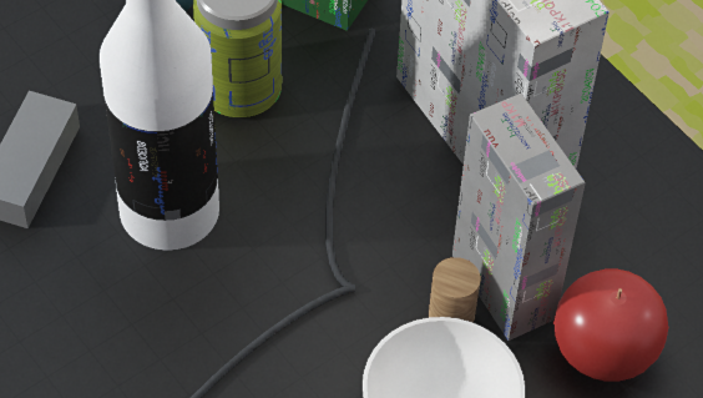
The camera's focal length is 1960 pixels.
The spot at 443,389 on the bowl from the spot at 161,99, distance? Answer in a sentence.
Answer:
The spot at 443,389 on the bowl and the spot at 161,99 are 0.29 m apart.
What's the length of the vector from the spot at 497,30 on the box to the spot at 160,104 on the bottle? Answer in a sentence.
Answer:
A straight line from the spot at 497,30 on the box to the spot at 160,104 on the bottle would be 0.24 m long.
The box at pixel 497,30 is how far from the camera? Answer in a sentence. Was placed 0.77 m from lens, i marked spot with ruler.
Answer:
Measured from the camera, the box at pixel 497,30 is 0.77 m away.
